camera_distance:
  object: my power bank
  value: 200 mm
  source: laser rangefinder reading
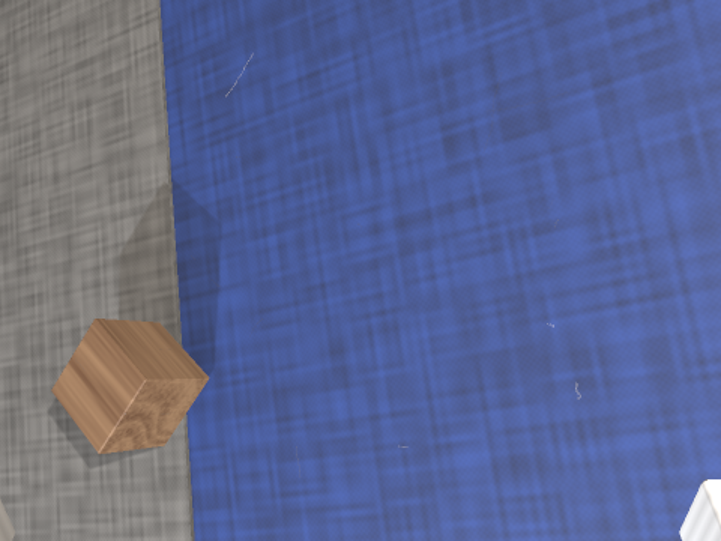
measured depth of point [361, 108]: 367 mm.
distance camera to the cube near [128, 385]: 357 mm.
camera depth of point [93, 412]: 366 mm.
